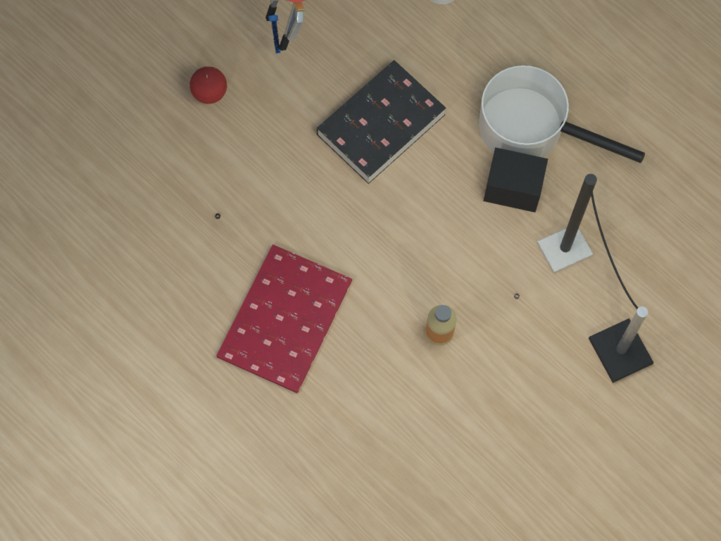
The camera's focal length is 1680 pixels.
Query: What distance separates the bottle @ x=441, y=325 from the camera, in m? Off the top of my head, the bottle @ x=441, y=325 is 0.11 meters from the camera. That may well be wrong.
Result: 3.12 meters.
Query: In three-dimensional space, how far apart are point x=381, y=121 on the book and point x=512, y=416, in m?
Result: 0.64 meters.
